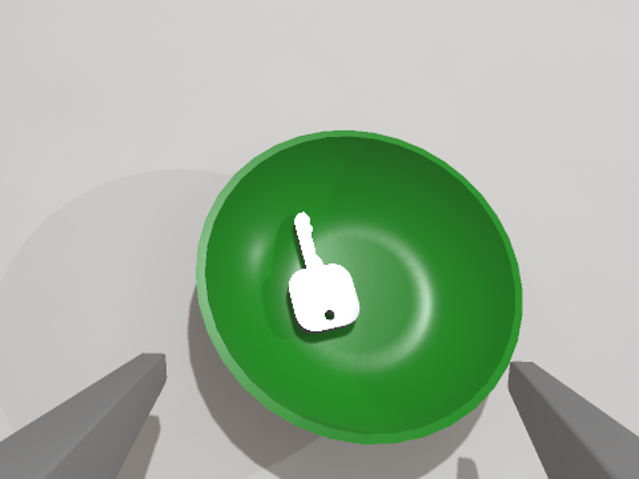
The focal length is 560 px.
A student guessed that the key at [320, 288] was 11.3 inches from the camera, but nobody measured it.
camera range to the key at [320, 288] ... 8.4 inches
